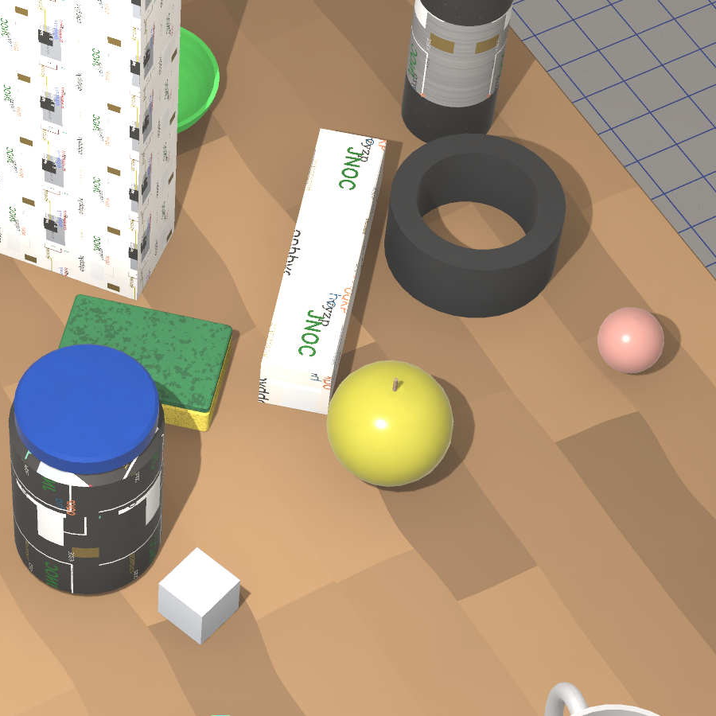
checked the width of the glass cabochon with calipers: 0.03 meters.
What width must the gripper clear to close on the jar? roughly 0.08 meters
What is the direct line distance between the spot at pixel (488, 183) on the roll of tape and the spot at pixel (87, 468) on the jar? Just about 0.39 meters.
